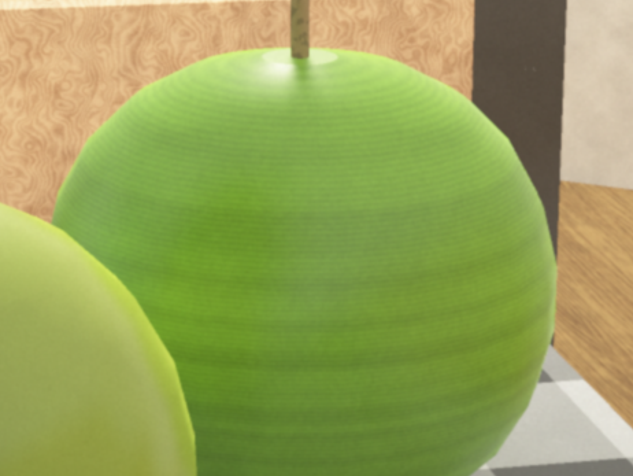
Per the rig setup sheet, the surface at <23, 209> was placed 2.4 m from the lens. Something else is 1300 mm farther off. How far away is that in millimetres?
3700 mm.
